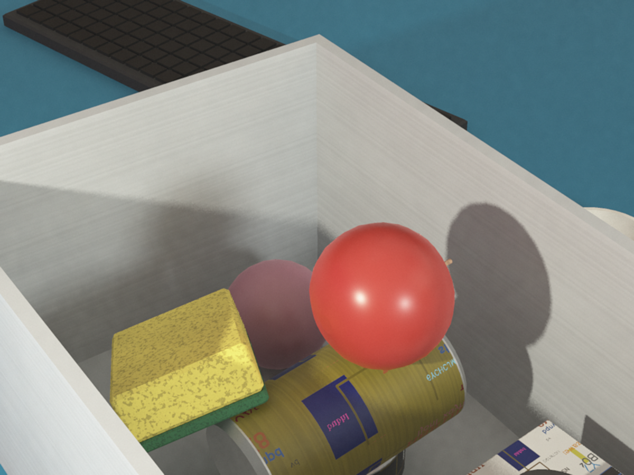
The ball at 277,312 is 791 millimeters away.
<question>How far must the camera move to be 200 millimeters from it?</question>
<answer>Going by the figure you gave, it's 591 millimeters.</answer>
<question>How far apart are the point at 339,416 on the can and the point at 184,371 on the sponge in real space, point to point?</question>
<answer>I get 88 millimeters.</answer>
